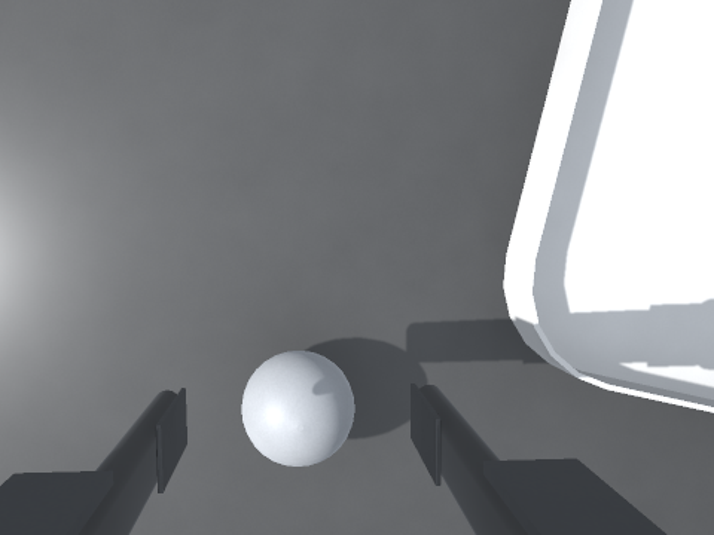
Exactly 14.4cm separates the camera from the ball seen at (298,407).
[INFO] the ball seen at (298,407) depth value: 14.4cm
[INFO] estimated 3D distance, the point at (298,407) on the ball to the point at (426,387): 4.4cm
